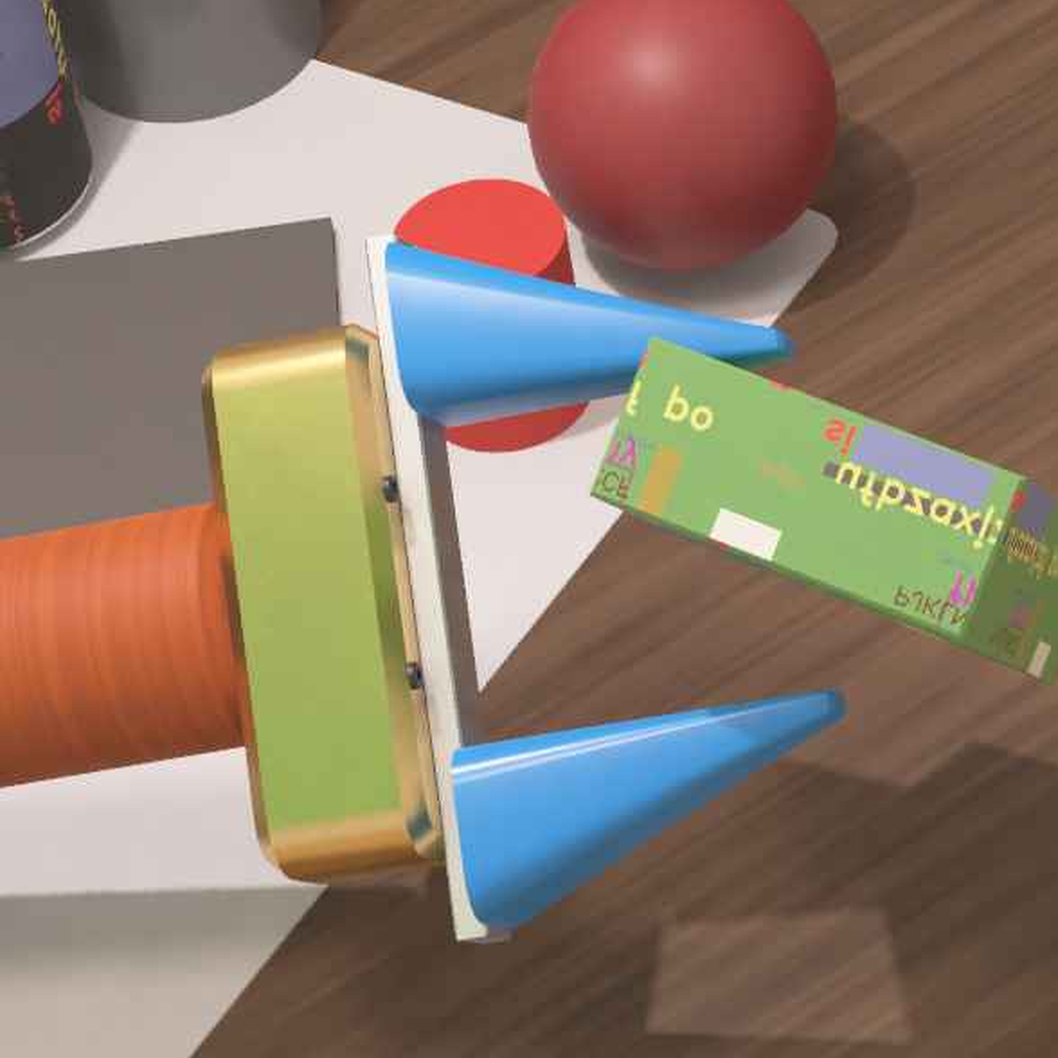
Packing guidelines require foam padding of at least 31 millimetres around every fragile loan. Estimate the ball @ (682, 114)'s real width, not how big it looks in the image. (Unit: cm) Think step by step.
Depth ≈ 115.2 cm
Edges: (572, 4), (791, 223)
Size in the image = √((791 − 572)² + (223 − 4)²) = 310 px
Focal length ≈ 5430 px
Physical size = depth × size in the image ÷ focal length = 115.2 × 310 ÷ 5430 = 6.6 cm
